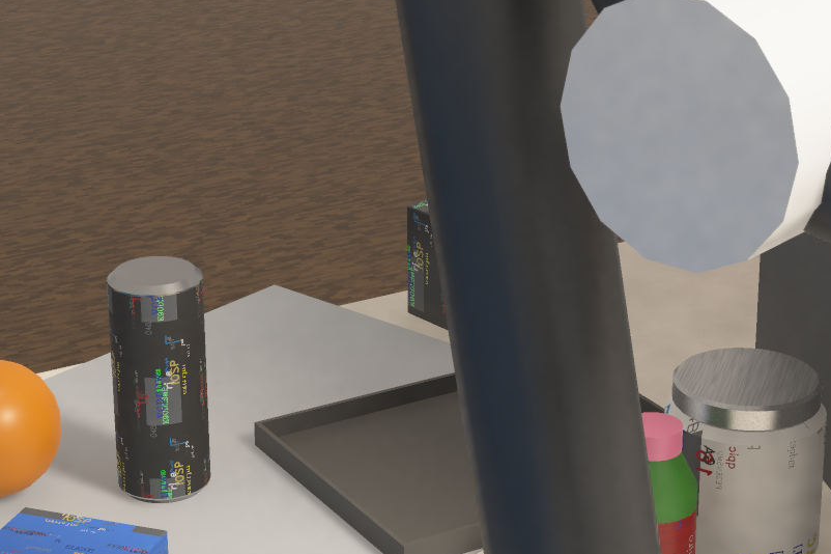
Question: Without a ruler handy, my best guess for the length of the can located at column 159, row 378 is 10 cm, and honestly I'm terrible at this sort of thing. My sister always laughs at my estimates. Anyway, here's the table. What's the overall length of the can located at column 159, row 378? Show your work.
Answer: Depth ≈ 126.8 cm
Edge pixels: (153, 256), (164, 502)
Apparent size = √((164 − 153)² + (502 − 256)²) = 246 px
Focal length ≈ 2240 px
Actual size = depth × apparent size / focal length = 126.8 × 246 / 2240 = 13.9 cm
